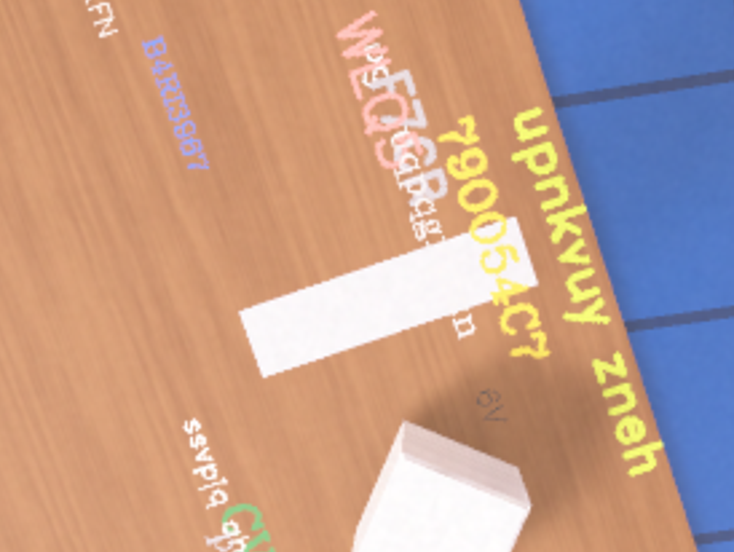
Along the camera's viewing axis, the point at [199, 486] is 21.8 cm out.
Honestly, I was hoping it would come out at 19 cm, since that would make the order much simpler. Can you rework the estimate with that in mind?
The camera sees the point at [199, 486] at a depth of 21.8 cm.
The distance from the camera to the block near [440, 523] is 18.7 cm.
